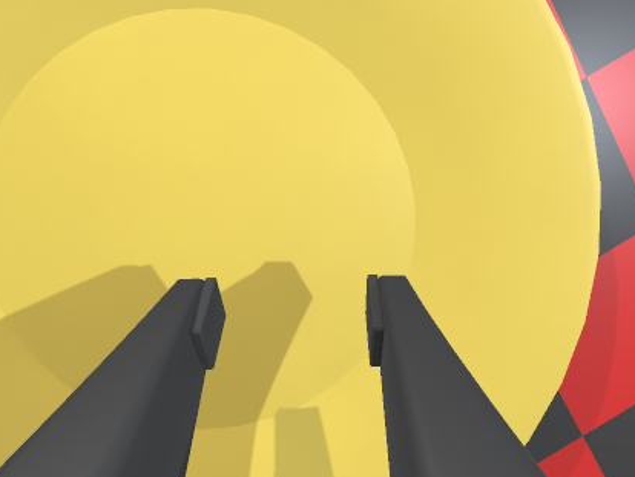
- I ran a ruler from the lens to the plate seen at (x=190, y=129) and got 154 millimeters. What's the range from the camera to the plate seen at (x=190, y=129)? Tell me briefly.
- Depth: 154 millimeters.
